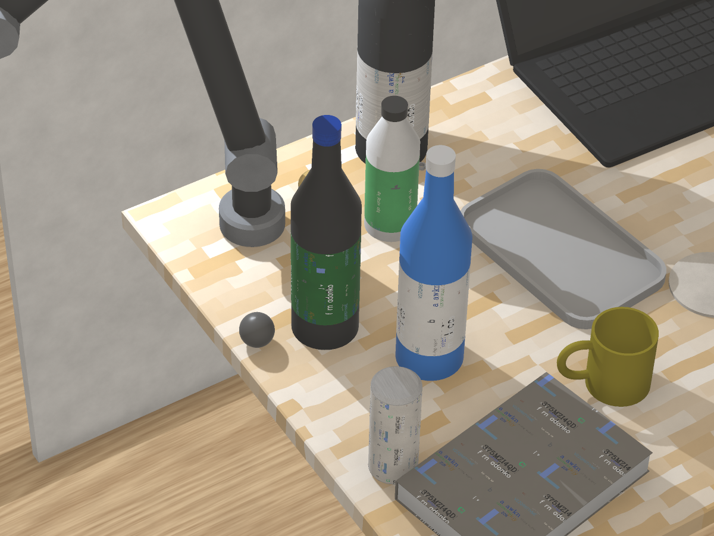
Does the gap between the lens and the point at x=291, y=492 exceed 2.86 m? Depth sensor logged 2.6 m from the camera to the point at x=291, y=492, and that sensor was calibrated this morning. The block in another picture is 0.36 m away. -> no
